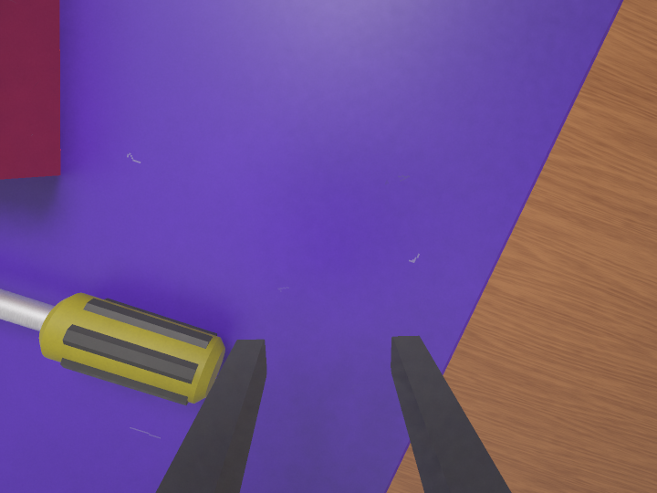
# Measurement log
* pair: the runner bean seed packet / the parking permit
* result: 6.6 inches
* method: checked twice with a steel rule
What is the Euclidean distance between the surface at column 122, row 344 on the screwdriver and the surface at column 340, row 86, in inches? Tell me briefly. That's roughly 4.4 inches.
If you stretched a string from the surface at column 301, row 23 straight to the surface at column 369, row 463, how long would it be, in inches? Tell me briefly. It comes to 6.8 inches.
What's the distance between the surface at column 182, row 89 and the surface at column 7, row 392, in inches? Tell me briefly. 5.7 inches or so.
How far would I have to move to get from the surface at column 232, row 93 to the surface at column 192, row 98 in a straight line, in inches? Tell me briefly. Roughly 0.5 inches in a straight line.
